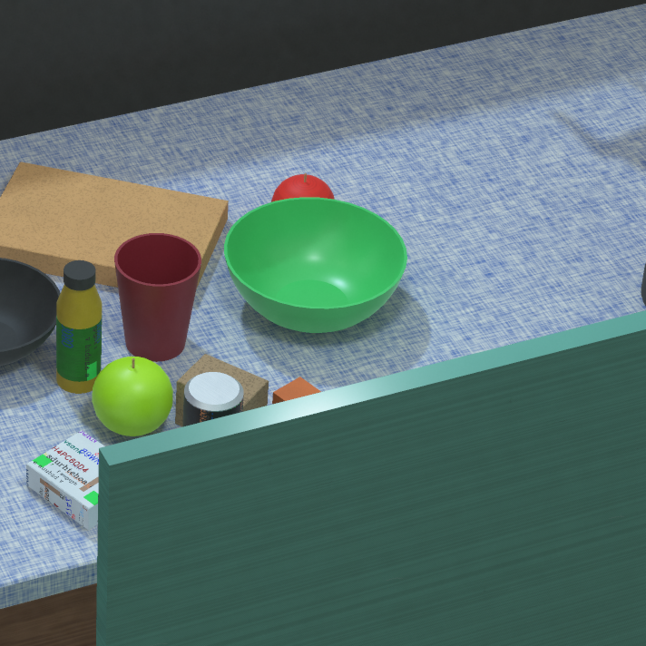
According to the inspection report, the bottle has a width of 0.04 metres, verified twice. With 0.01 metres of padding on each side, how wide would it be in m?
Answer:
It works out to 0.06 metres.
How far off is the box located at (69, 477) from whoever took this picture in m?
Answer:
The camera is 2.45 metres from the box located at (69, 477).
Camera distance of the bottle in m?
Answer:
That's 2.53 metres.
